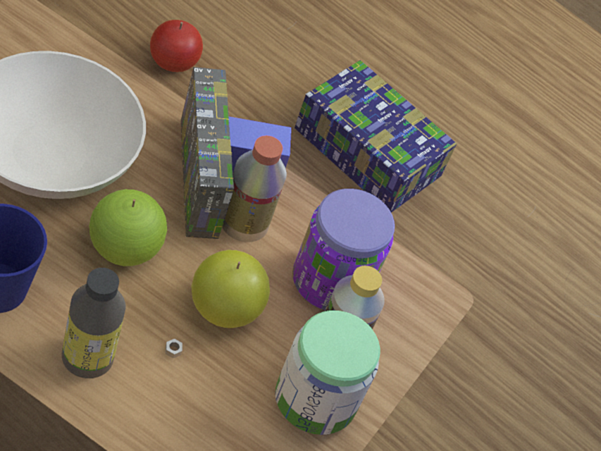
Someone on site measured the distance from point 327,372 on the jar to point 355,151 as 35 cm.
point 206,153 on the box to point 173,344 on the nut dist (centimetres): 20
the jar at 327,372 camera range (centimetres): 137
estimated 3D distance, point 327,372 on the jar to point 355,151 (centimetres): 35
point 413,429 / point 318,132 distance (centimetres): 38
